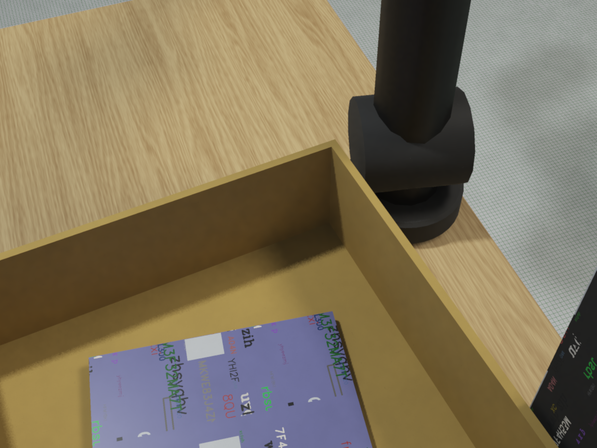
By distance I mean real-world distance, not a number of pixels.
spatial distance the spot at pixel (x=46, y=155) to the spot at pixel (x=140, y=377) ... 34.8 cm.
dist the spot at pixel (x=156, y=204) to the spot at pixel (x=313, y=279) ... 18.6 cm.
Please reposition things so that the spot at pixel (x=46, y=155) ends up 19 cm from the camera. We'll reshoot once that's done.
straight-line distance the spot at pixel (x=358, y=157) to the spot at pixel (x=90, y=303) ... 30.9 cm.
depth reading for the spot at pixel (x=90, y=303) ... 75.9 cm.
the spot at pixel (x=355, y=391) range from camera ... 69.1 cm.
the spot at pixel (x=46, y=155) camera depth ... 91.8 cm.
